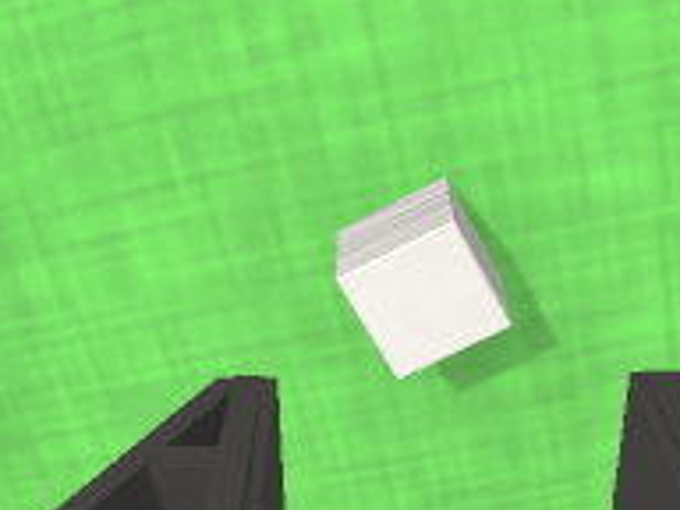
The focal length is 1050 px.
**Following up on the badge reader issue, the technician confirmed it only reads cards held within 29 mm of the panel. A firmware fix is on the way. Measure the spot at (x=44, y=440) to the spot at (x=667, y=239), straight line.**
184 mm.

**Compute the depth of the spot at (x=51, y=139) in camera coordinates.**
258 mm.

